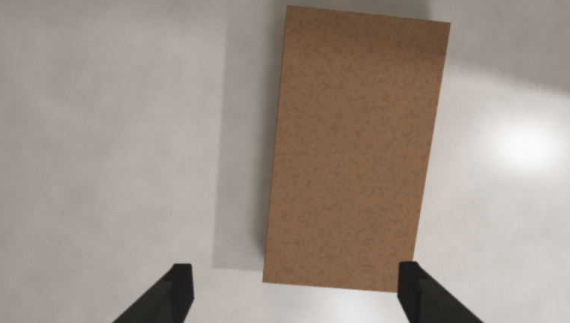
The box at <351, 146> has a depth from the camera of 34.8 centimeters.
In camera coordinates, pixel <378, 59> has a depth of 33.4 centimeters.
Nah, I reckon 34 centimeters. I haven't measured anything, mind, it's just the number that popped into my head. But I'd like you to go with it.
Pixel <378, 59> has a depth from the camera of 33.4 centimeters.
